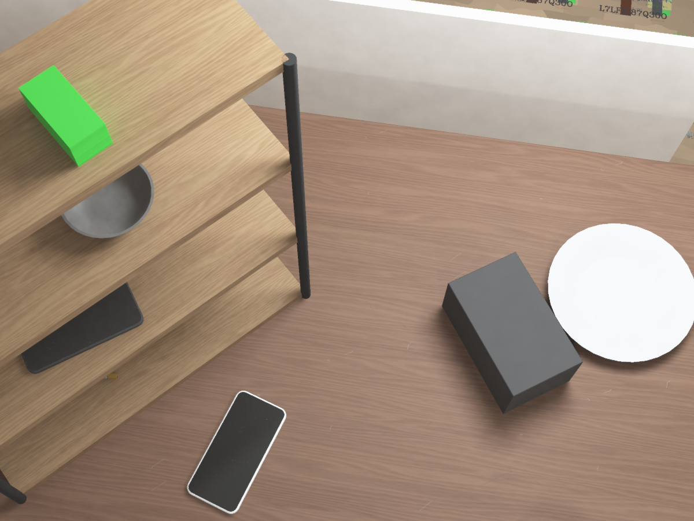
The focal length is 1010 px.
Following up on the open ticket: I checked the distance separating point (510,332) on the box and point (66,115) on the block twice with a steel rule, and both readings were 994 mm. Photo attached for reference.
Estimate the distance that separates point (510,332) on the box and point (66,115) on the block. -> 994 mm
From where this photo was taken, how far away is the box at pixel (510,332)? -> approx. 1908 mm
